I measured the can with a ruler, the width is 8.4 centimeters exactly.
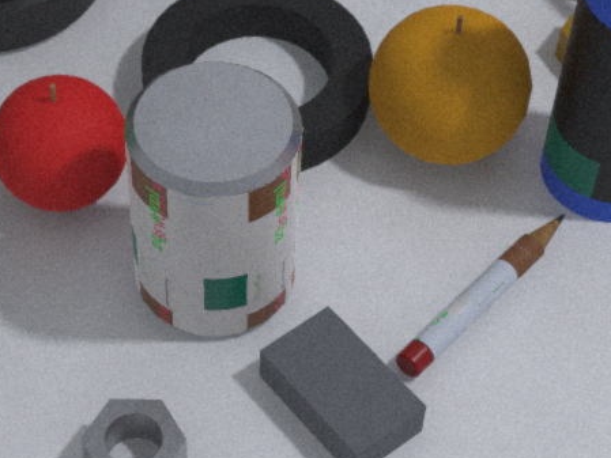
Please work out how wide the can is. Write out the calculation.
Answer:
Physical size = 8.4 cm (given)
Answer: 8.4 cm
